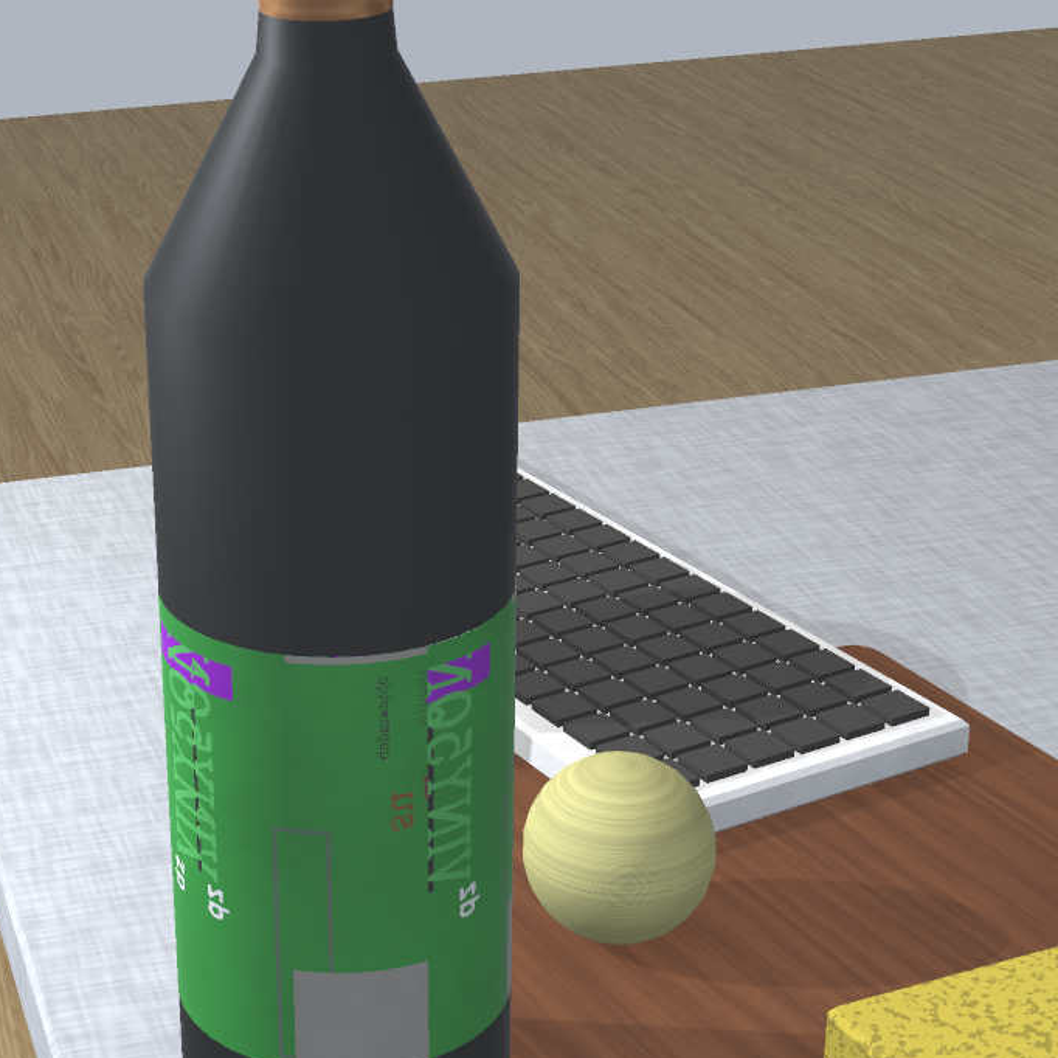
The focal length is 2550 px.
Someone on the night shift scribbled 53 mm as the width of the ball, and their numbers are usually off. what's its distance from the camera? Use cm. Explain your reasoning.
Physical size ≈ 5.5 cm
Opposite edges: (551, 779), (687, 915)
Apparent size = √((687 - 551)² + (915 - 779)²) = 192 px
Depth = focal length · physical size / apparent size = 2550 · 5.5 / 192 = 73.0 cm
